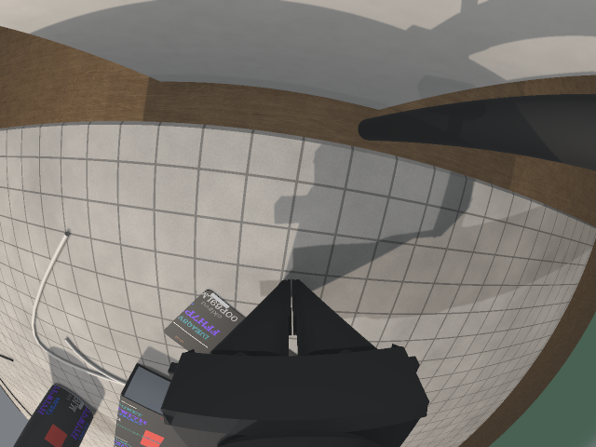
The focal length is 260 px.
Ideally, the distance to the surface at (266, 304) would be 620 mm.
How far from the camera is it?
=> The camera sees the surface at (266, 304) at a depth of 114 mm.
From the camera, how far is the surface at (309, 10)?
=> The z-distance from the camera to the surface at (309, 10) is 289 mm.
